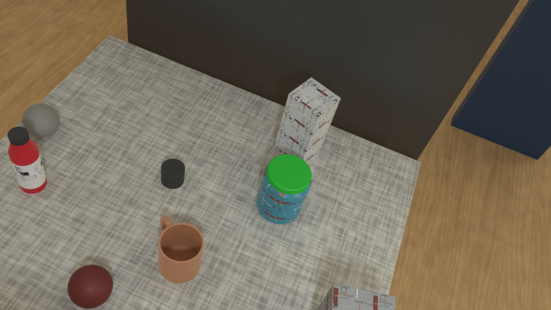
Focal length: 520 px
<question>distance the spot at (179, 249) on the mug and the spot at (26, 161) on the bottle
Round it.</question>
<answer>Approximately 11 inches.</answer>
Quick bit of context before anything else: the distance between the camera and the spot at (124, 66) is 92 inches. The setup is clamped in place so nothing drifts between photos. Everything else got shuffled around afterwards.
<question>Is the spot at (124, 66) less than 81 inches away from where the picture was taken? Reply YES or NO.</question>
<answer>NO</answer>
